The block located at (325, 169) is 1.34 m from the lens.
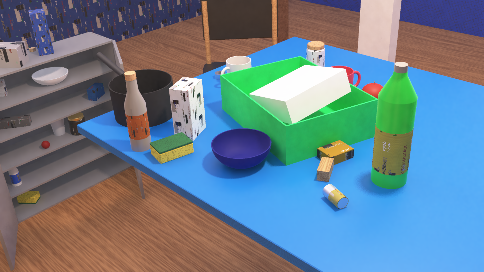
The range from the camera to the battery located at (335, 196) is 1.24 m.
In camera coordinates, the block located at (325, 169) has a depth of 1.34 m.
